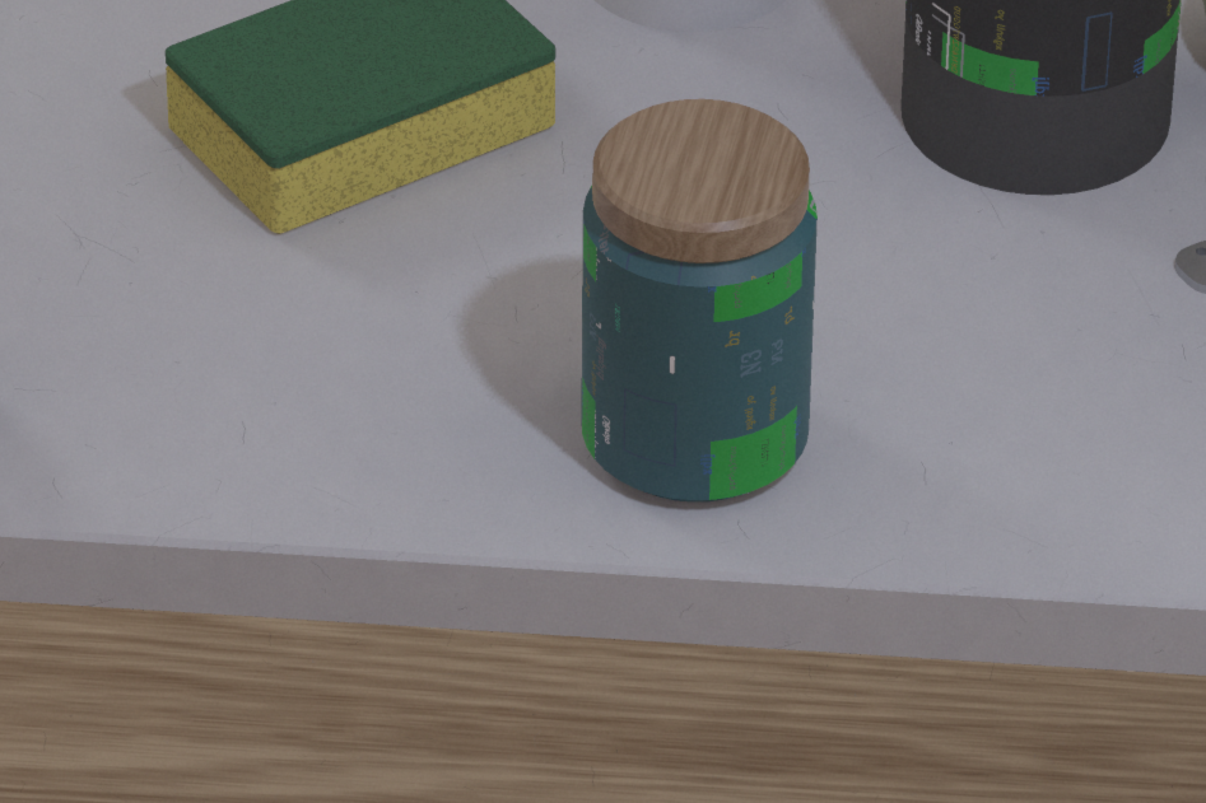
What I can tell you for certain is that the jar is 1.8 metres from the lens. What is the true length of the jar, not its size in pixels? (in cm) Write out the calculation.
Distance = 180.0 cm (given)
Edges: (689, 500), (704, 100)
Apparent span = sqrt((704 - 689)**2 + (500 - 100)**2) = 400 px
Focal length ~ 5910 px
Physical span = distance * apparent span / focal length = 180.0 * 400 / 5910 = 12.2 cm
